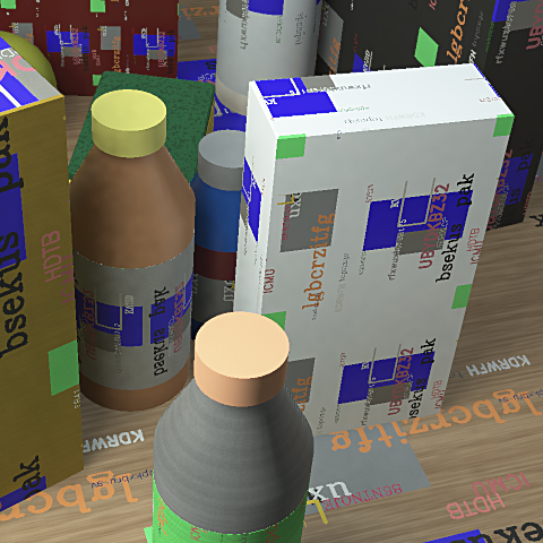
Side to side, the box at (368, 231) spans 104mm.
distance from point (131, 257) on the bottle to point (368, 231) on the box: 100mm
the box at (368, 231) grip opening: 104mm
